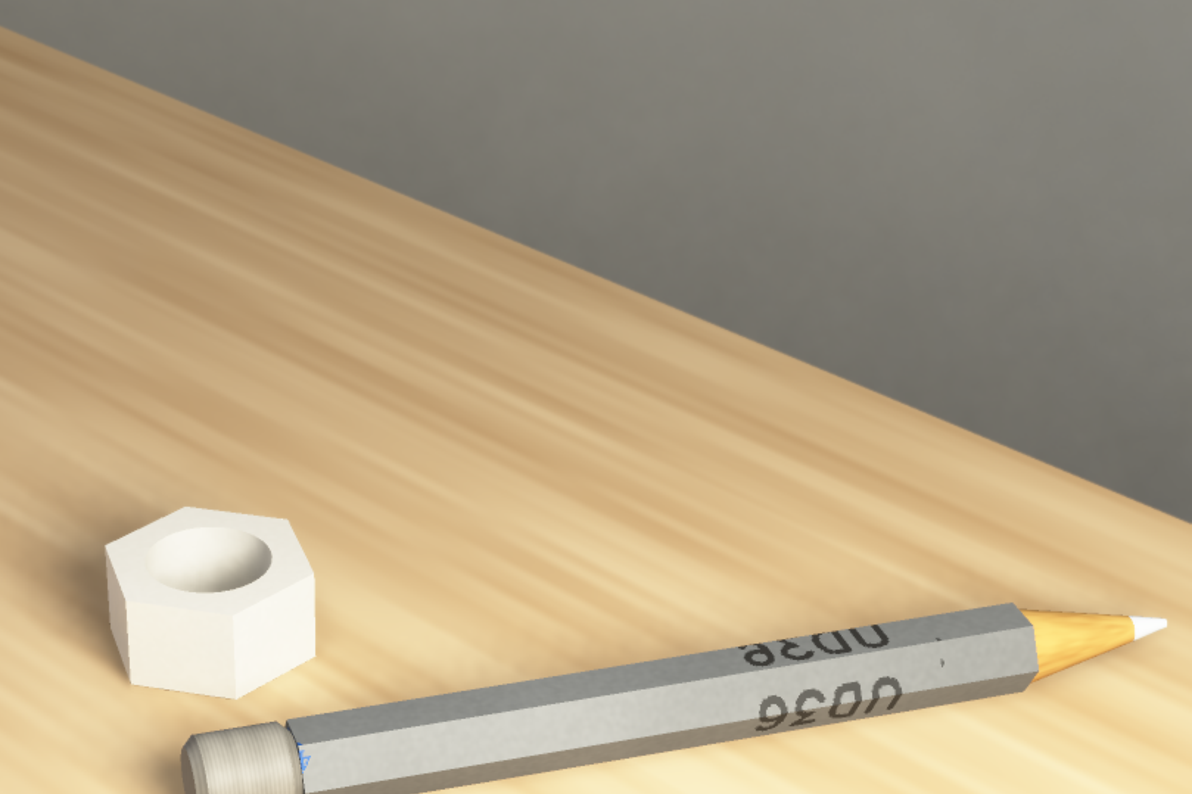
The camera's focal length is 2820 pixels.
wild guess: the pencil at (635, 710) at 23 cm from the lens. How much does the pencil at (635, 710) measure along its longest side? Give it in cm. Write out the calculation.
Distance from the camera ≈ 27.1 cm
Edges: (183, 784), (1165, 621)
Apparent size = √((1165 - 183)² + (784 - 621)²) = 995 px
Physical size = distance from the camera · apparent size / focal length = 27.1 · 995 / 2820 = 9.6 cm
